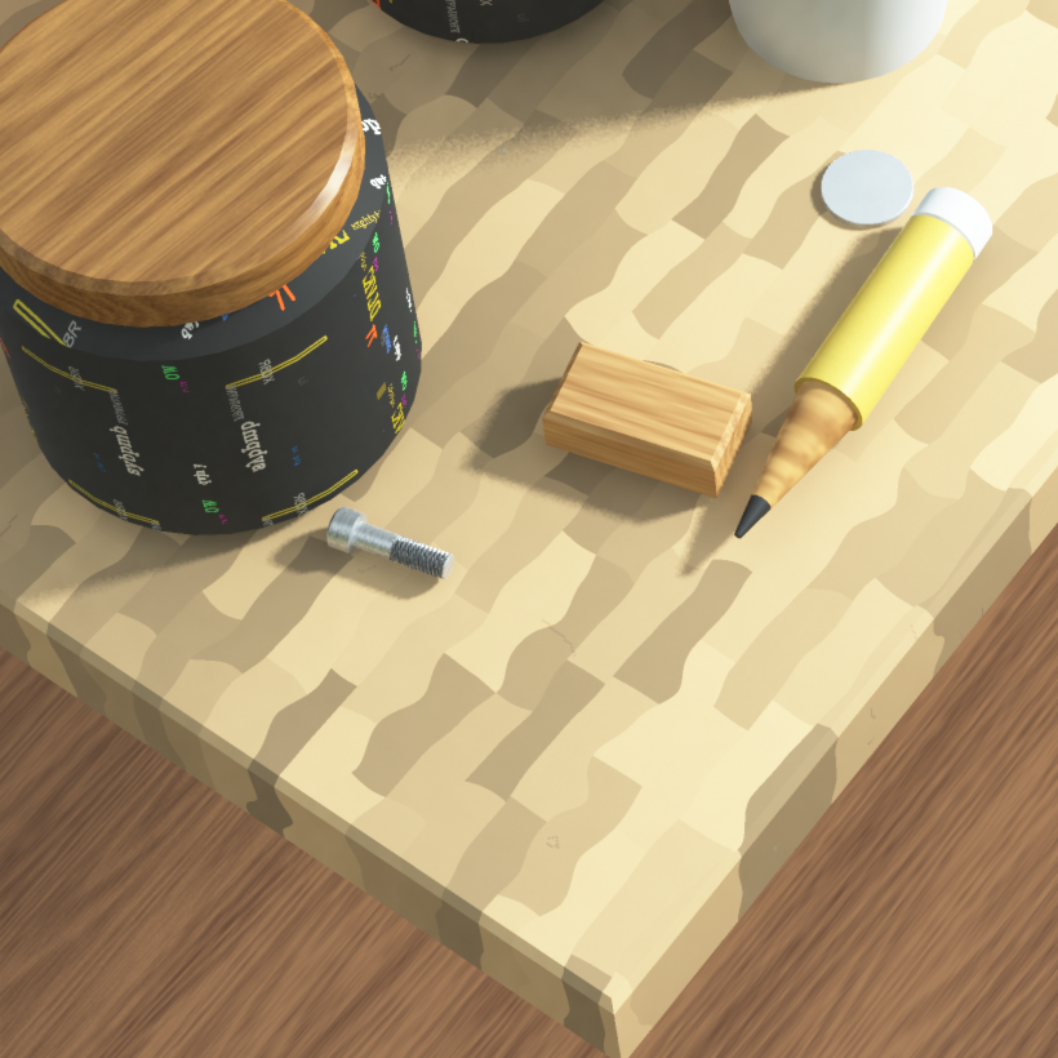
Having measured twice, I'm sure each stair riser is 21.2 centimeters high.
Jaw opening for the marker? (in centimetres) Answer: 1.7 centimeters
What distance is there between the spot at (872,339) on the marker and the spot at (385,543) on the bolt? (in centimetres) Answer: 11.5 centimeters
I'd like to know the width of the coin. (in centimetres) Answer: 2.1 centimeters
